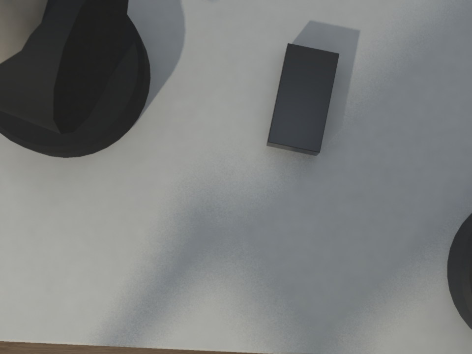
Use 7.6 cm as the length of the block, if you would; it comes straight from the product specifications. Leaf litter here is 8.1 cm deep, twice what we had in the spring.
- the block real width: 3.8 cm
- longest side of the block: 7.6 cm
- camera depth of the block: 44.7 cm
